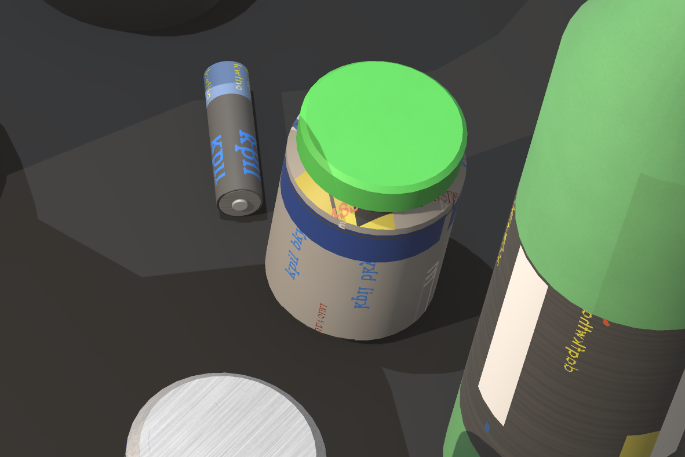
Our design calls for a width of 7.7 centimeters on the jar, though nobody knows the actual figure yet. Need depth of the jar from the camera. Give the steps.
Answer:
True span ≈ 6.6 cm
Edge pixels: (280, 177), (452, 223)
Span in pixels = √((452 - 280)² + (223 - 177)²) = 178 px
Focal length ≈ 3070 px
Distance from the camera = focal length × true span / span in pixels = 3070 × 6.6 / 178 = 113.8 cm
